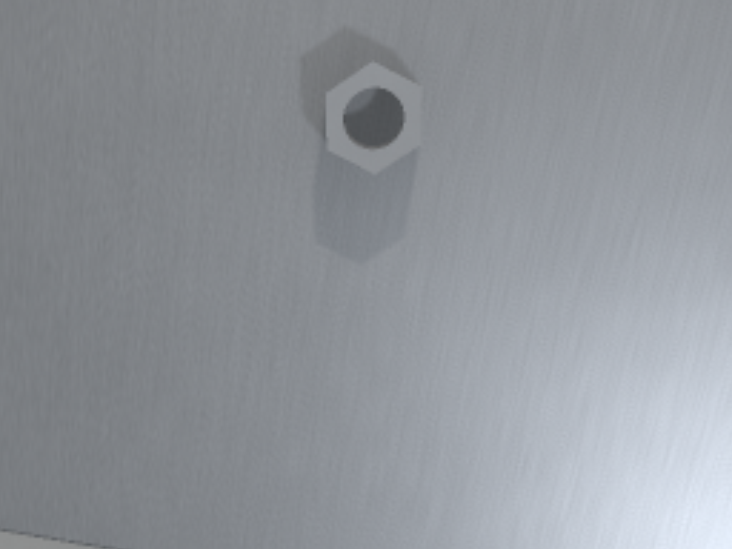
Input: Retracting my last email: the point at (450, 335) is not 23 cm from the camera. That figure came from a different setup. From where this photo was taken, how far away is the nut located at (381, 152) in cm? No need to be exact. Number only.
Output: 31
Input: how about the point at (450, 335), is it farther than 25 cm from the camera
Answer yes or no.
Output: Yes.
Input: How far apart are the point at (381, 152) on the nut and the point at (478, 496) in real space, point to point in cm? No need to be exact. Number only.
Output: 11
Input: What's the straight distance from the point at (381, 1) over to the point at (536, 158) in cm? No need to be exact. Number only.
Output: 6
